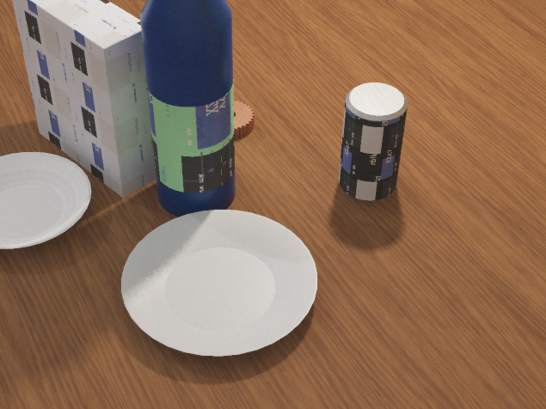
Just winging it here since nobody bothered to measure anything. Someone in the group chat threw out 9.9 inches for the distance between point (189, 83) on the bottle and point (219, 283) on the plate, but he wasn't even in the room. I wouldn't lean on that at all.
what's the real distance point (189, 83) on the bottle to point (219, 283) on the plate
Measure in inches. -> approx. 8.1 inches
